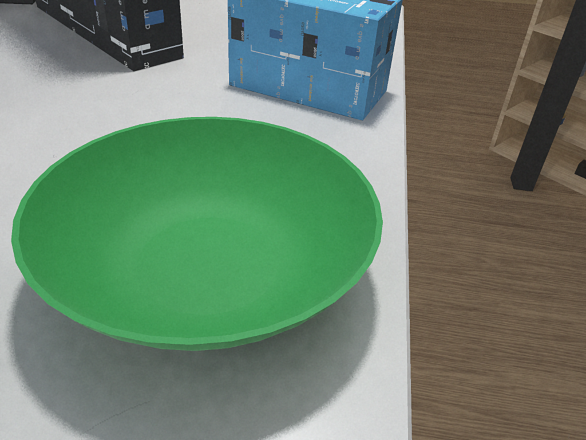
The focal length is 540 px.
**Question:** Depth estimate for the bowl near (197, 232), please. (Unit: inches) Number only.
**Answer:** 12.1

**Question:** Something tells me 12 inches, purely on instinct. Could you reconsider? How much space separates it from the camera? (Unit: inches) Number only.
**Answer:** 12.1

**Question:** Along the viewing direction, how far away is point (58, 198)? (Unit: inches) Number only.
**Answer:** 10.9

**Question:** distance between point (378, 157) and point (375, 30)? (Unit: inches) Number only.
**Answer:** 3.6

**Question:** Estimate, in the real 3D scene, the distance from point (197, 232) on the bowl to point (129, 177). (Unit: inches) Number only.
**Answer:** 2

